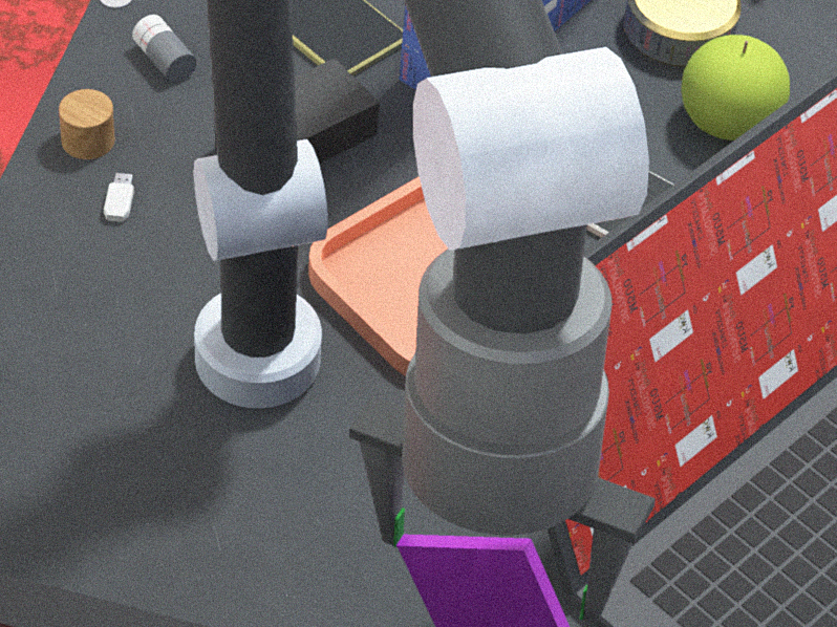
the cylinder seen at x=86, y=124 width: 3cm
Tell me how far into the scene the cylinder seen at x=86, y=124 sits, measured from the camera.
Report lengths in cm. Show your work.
Physical span ≈ 3.0 cm, as given
Edge pixels: (59, 125), (112, 122)
Apparent span = √((112 - 59)² + (125 - 122)²) = 53 px
Focal length ≈ 2230 px
Depth = focal length × physical span / apparent span = 2230 × 3.0 / 53 = 126.2 cm
